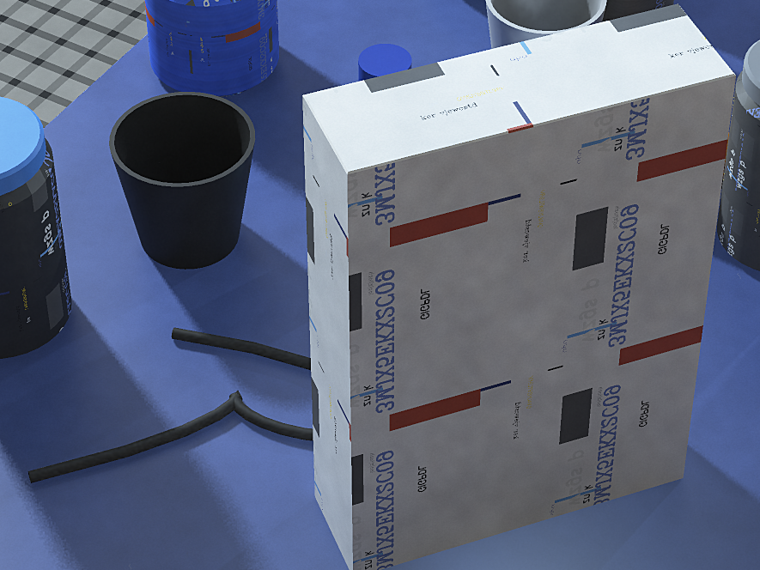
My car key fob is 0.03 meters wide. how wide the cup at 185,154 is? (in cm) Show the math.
Depth ≈ 129.2 cm
Edge pixels: (126, 199), (251, 157)
Size in the image = √((251 - 126)² + (199 - 157)²) = 132 px
Focal length ≈ 2230 px
Actual size = depth × size in the image / focal length = 129.2 × 132 / 2230 = 7.6 cm
